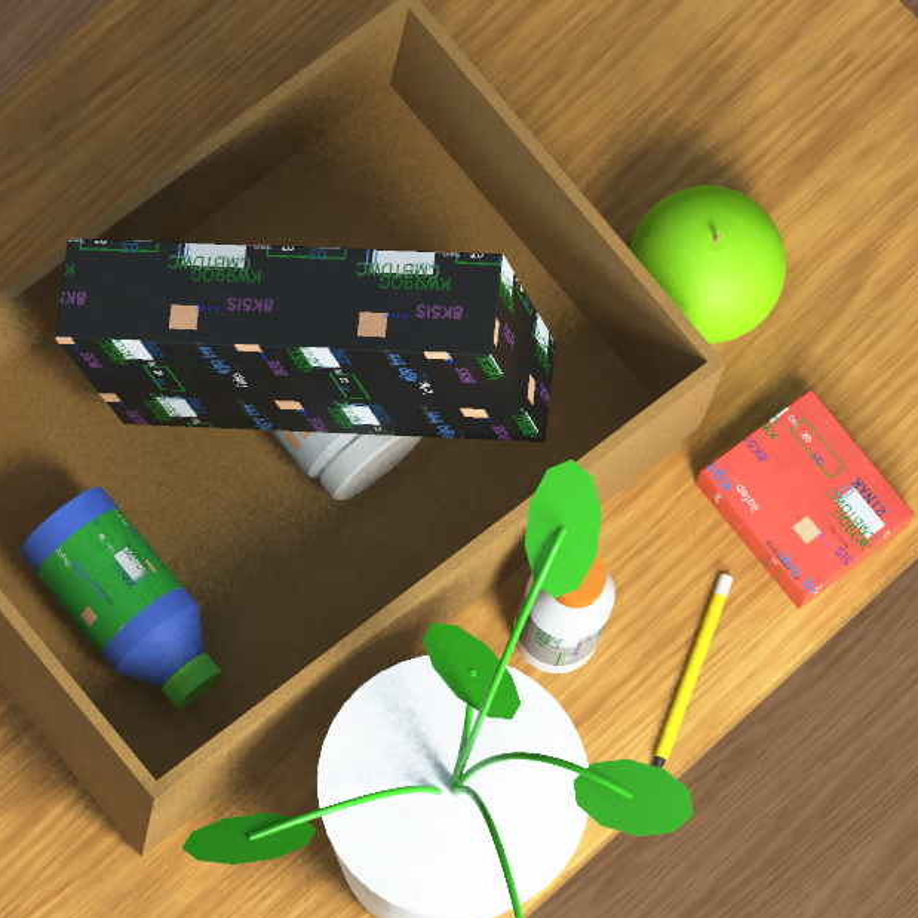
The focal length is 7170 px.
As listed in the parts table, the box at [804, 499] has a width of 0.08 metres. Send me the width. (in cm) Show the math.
Real span = 8.0 cm (given)
Answer: 8.0 cm
